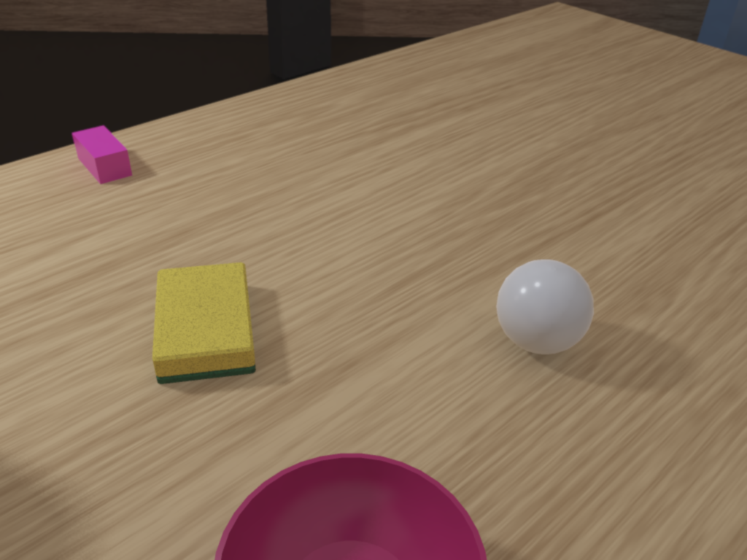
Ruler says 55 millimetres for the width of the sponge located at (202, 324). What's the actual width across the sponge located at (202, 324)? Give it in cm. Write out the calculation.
Physical size ≈ 5.5 cm, as given
No estimate is needed, so the answer is 5.5 cm.
